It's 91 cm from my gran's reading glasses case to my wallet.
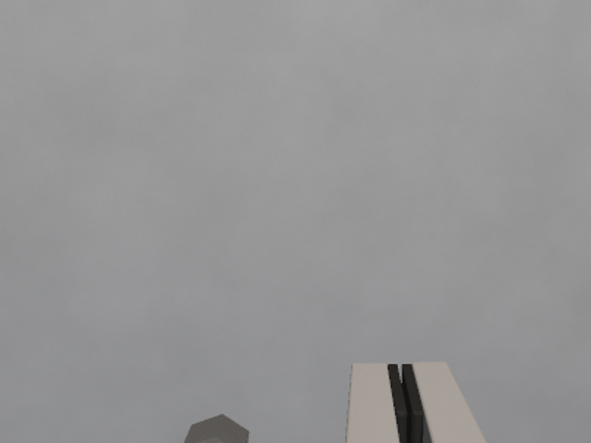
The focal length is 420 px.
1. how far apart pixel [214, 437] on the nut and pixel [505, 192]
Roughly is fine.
20 cm.
